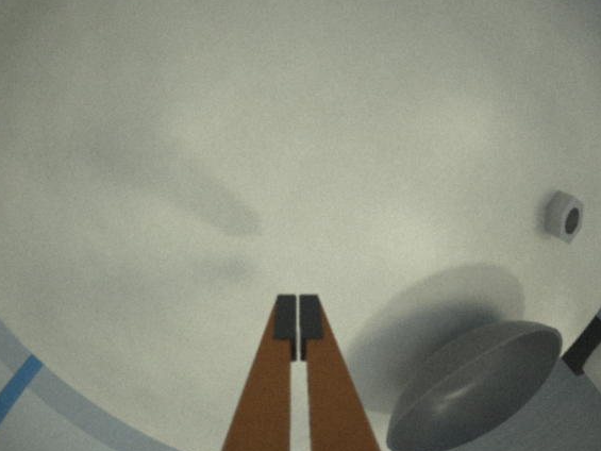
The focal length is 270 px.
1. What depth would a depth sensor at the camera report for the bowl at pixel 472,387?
181 mm
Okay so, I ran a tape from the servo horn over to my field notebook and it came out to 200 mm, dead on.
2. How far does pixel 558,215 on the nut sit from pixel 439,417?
200 mm
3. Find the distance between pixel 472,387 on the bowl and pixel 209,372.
238 mm
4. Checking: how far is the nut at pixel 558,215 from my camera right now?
118 mm
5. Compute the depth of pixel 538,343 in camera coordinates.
136 mm
